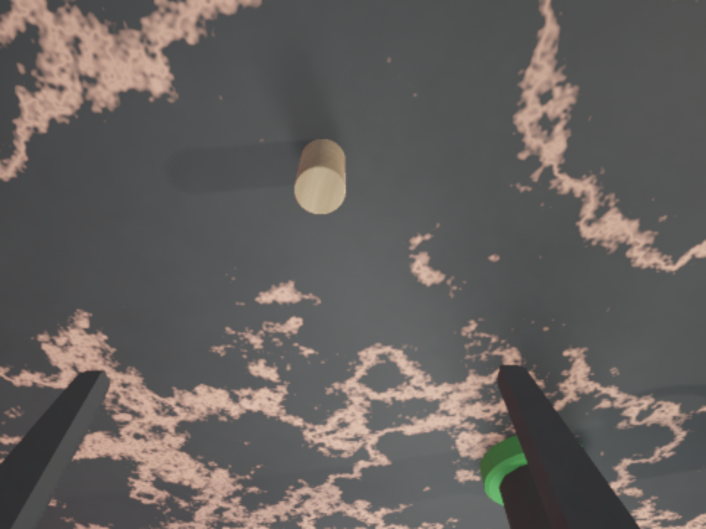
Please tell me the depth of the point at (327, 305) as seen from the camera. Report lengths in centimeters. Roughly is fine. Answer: 30 centimetres
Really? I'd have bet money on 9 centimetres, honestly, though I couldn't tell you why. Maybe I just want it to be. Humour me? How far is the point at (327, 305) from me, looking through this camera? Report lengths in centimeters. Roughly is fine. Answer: 30 centimetres
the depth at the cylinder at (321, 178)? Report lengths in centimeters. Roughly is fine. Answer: 21 centimetres
